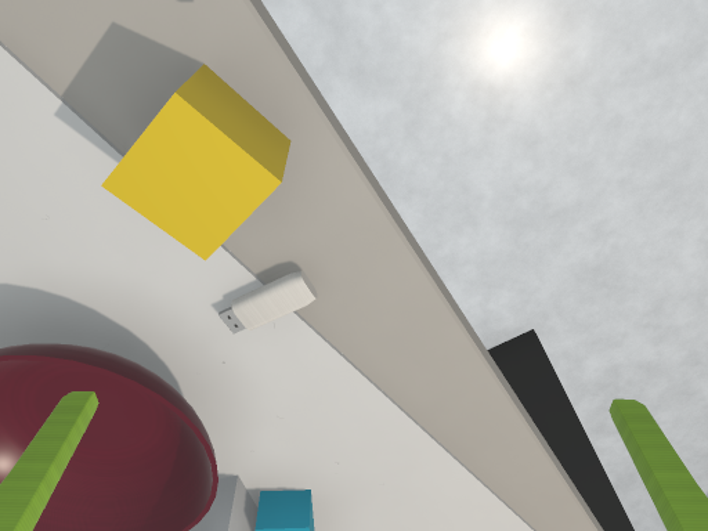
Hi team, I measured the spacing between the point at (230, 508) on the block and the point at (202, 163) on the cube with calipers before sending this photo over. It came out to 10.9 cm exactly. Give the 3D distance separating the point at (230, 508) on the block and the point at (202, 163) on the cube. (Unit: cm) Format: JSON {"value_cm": 10.9}
